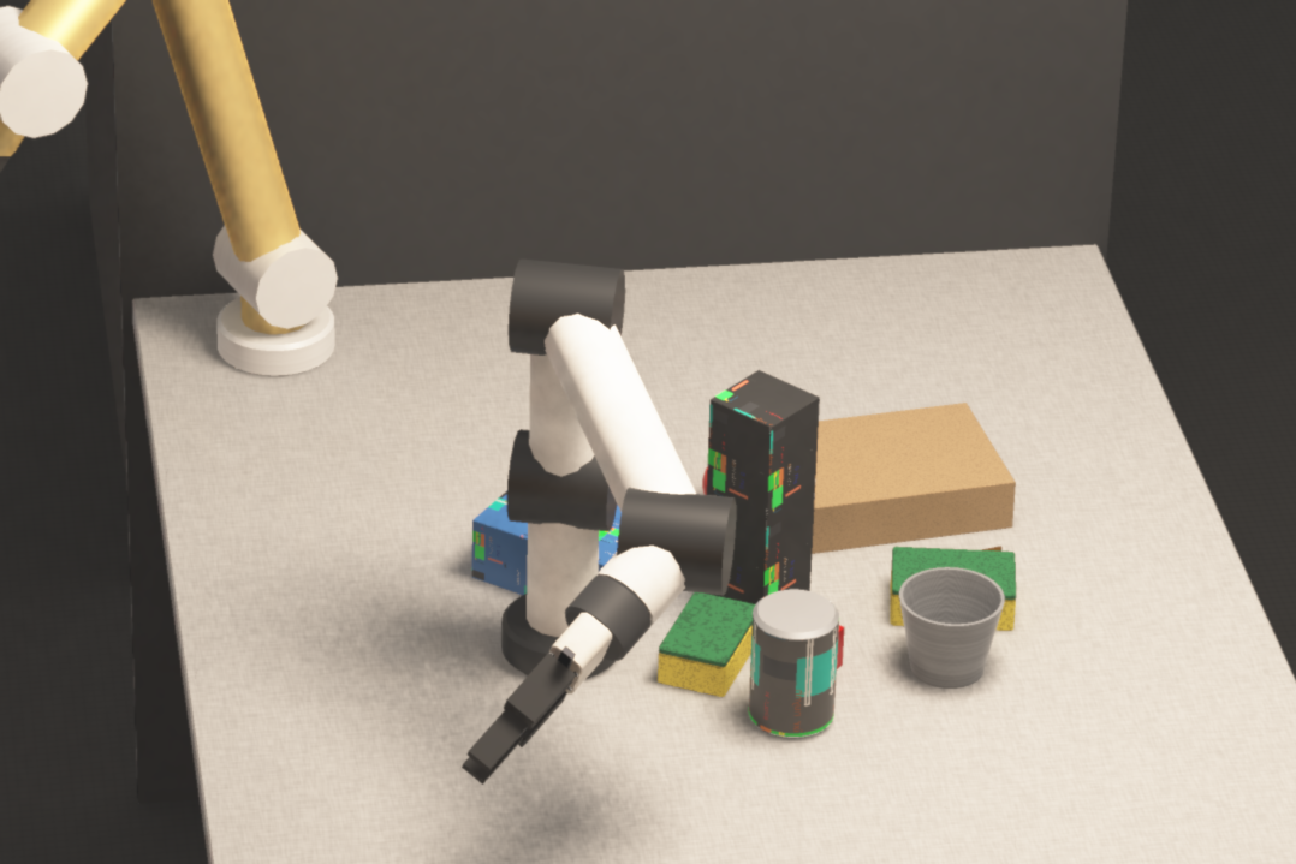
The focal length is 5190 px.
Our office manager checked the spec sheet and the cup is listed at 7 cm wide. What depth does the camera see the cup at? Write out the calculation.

True size = 7.0 cm, as given
Endpoints: (904, 627), (996, 627)
Size in the image = 996 - 904 = 92 px
Depth = focal length · true size / size in the image = 5190 · 7.0 / 92 = 394.9 cm
